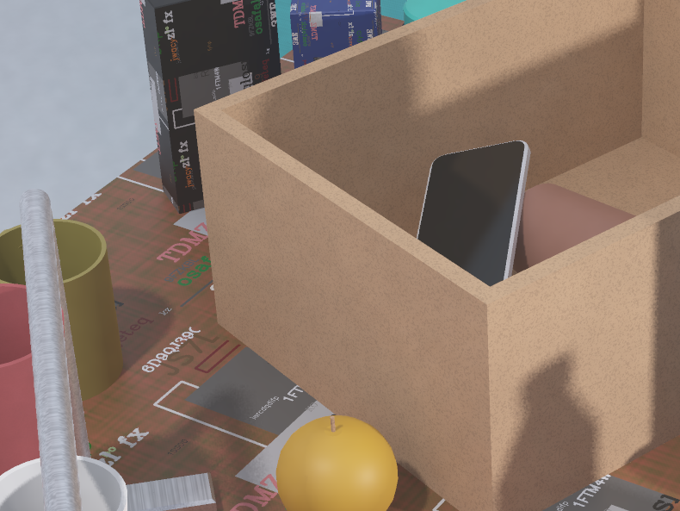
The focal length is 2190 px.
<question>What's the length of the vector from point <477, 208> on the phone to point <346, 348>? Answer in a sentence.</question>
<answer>My estimate is 17 centimetres.</answer>
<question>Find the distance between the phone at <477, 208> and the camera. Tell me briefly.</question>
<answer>Maybe 149 centimetres.</answer>
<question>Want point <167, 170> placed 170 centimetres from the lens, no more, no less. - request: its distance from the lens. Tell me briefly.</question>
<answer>Roughly 165 centimetres from the viewpoint.</answer>
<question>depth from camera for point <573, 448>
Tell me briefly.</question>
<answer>Approximately 133 centimetres.</answer>
